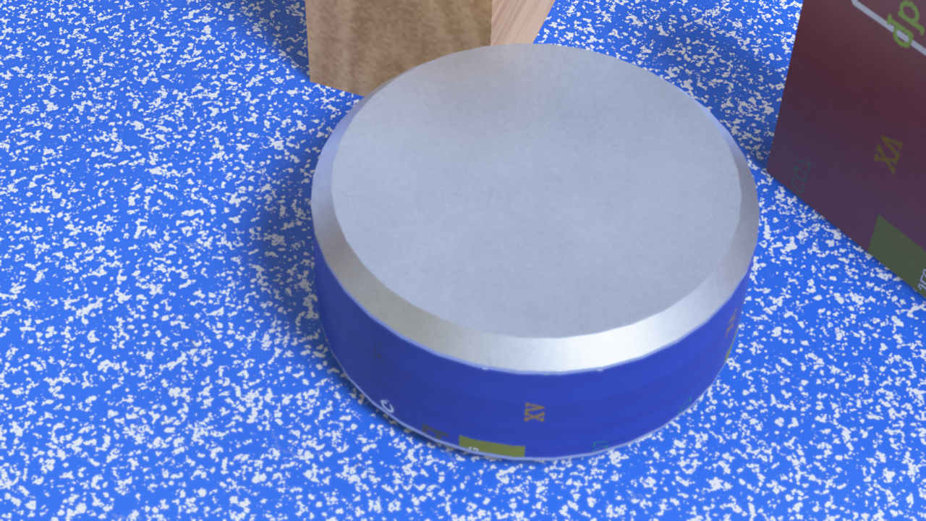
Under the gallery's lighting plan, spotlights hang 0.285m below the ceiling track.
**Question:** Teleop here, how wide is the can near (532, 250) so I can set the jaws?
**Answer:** 0.081m

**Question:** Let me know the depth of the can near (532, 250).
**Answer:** 0.311m

